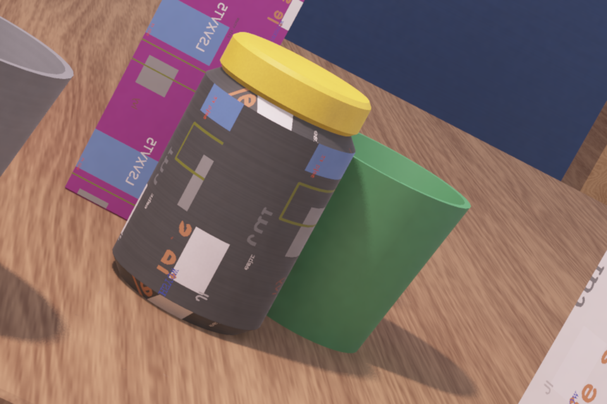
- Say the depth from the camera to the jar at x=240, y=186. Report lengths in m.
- 0.775 meters
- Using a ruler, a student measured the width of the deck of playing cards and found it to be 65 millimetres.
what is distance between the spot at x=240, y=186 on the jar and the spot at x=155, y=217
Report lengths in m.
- 0.038 meters
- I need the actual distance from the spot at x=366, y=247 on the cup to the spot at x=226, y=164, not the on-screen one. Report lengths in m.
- 0.097 meters
